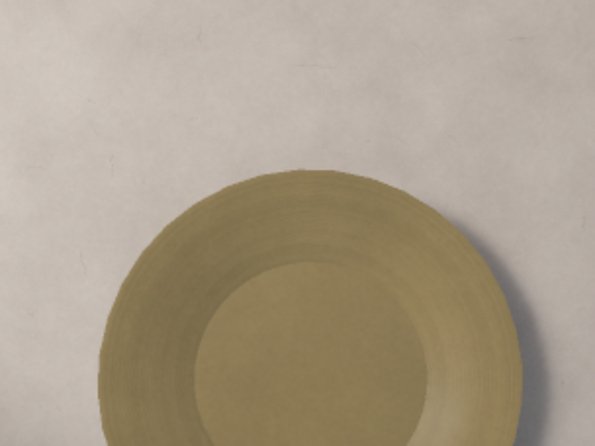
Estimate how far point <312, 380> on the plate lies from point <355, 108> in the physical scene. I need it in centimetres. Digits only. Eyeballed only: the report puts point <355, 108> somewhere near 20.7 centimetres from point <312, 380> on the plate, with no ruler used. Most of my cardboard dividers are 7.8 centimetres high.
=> 14.9
